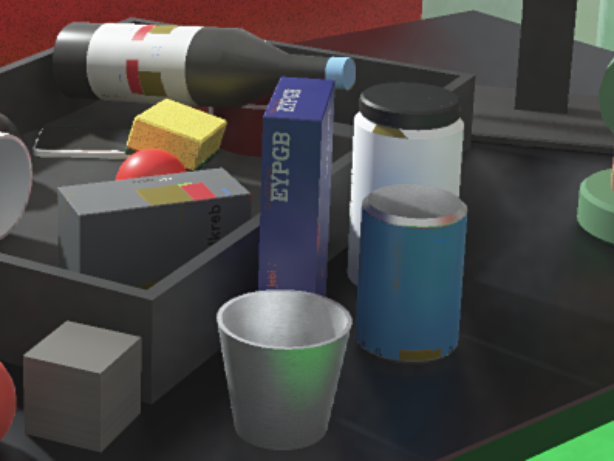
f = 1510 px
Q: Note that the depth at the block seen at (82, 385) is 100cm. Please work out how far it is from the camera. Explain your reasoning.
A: Depth = 100.0 cm (your figure)
There's nothing to calculate: the depth is 100.0 cm.
